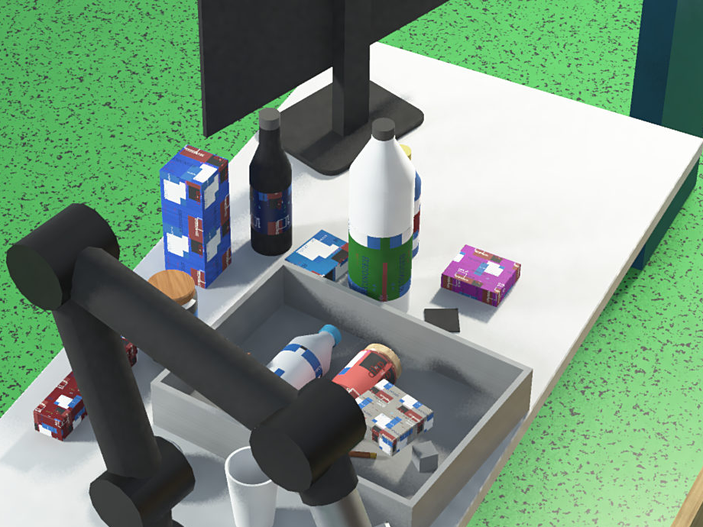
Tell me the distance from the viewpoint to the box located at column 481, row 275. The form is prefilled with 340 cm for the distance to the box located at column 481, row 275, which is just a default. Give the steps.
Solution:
True size ~ 9.5 cm
Edge pixels: (449, 264), (512, 287)
Apparent size = sqrt((512 - 449)**2 + (287 - 264)**2) = 67 px
Focal length ~ 2190 px
Distance from the camera = focal length * true size / apparent size = 2190 * 9.5 / 67 = 310.5 cm
